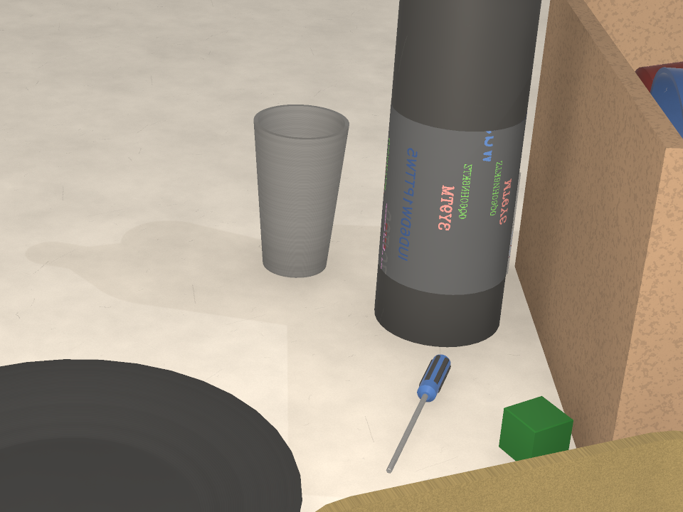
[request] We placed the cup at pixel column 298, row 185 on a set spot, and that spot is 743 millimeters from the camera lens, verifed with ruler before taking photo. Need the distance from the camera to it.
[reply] 743 millimeters.
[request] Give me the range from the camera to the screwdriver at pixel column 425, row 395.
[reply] About 660 millimeters.
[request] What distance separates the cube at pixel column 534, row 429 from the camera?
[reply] About 608 millimeters.
